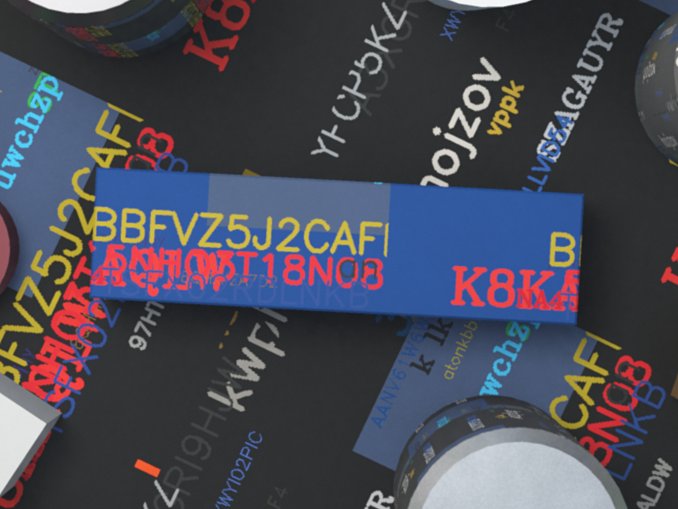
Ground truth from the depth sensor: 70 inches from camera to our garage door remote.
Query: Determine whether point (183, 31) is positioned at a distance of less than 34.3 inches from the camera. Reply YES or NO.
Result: YES.
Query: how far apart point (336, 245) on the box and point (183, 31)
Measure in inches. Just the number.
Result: 4
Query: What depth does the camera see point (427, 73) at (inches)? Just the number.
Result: 25.4
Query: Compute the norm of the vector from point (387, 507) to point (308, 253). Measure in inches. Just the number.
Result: 4.3
